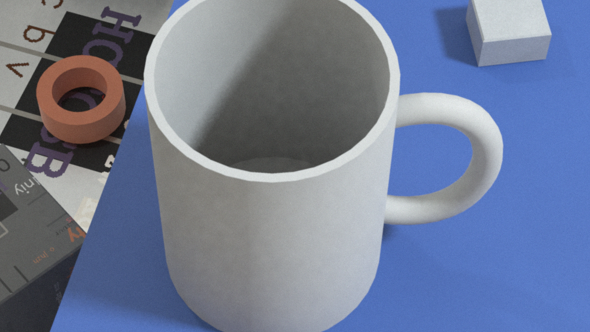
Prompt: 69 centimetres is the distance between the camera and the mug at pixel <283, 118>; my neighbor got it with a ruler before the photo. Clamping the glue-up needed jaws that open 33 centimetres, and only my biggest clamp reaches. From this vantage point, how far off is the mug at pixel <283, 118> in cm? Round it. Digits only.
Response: 69

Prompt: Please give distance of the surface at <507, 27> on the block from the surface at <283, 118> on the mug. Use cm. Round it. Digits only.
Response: 13

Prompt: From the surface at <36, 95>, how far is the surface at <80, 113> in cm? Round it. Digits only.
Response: 4

